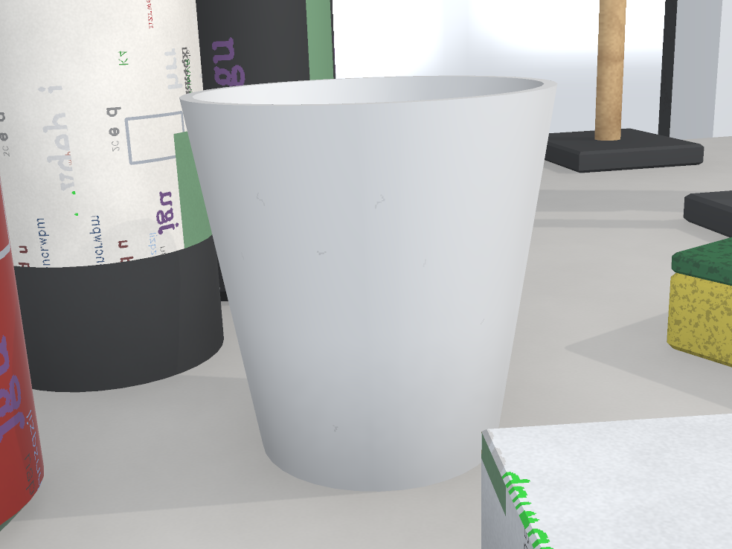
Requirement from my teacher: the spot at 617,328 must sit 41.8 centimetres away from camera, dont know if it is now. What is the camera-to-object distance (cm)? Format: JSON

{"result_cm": 30.8}

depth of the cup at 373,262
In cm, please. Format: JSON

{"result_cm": 18.2}

